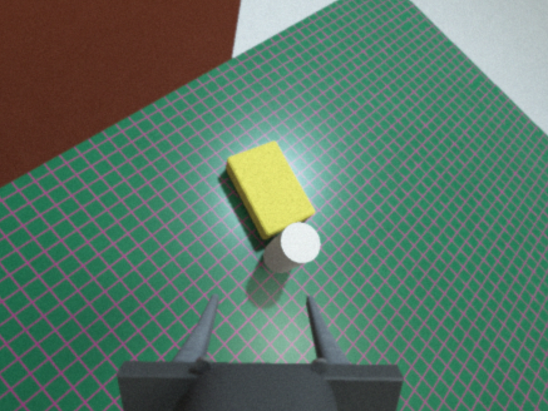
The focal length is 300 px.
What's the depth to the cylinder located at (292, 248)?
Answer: 278 mm
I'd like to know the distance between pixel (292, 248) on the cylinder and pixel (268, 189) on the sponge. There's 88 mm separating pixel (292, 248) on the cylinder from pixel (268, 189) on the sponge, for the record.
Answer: 88 mm
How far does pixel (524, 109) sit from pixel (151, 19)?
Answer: 1844 mm
